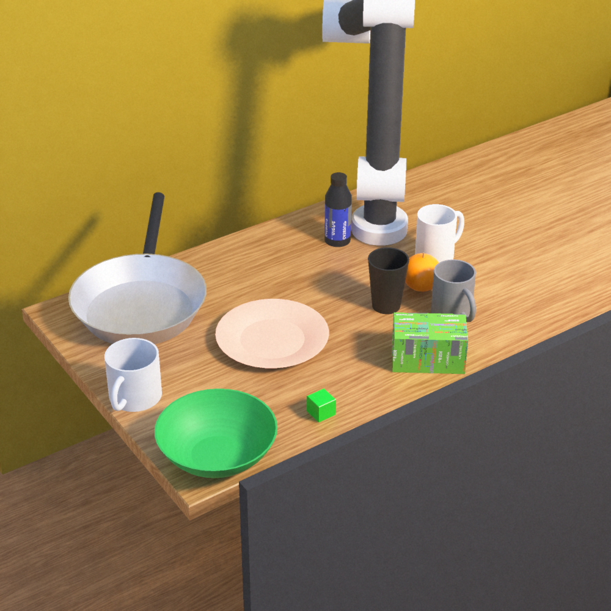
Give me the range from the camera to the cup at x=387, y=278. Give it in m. In camera coordinates, the cup at x=387, y=278 has a depth of 2.25 m.
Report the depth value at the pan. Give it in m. The range from the camera to the pan is 2.35 m.
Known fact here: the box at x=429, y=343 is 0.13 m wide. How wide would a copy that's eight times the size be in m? It works out to 1.04 m.
